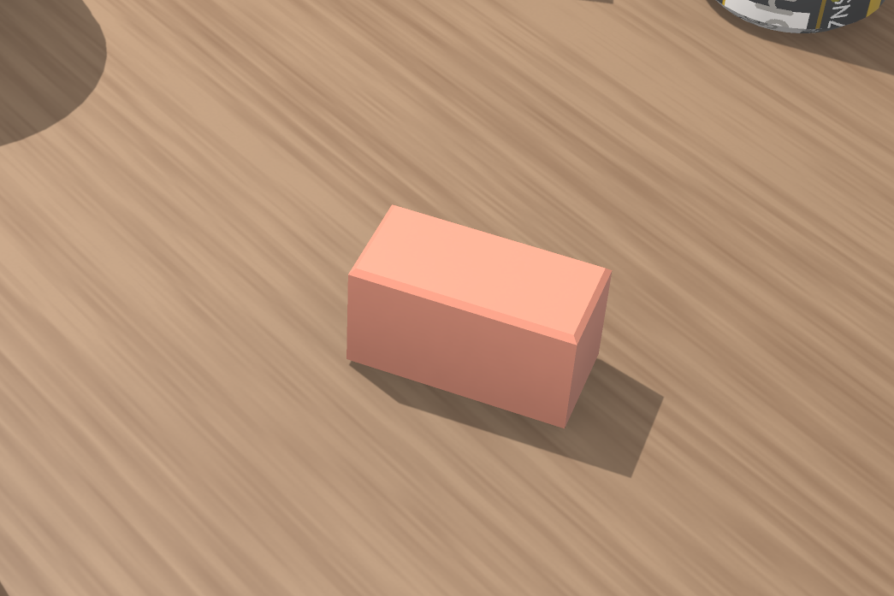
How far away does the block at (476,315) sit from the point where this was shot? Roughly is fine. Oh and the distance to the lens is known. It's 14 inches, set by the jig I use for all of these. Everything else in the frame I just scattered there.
14 inches

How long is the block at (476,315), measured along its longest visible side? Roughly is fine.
2 inches

